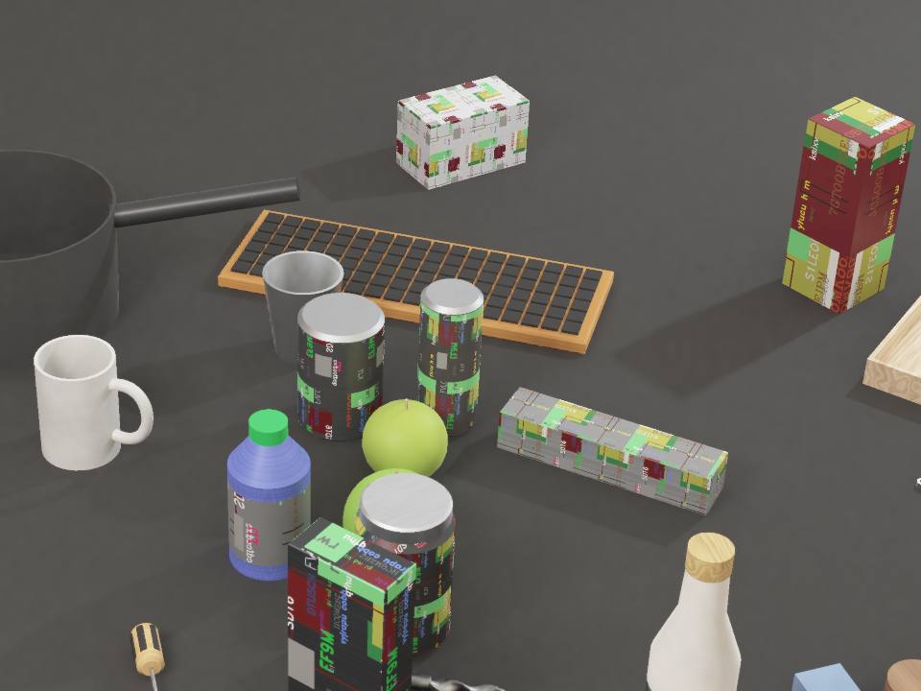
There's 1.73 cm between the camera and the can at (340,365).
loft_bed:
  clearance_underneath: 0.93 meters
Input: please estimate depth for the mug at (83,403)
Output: roughly 1.7 meters
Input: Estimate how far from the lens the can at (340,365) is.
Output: It looks closer to 1.73 meters, so I'd double-check that 1.73 cm.
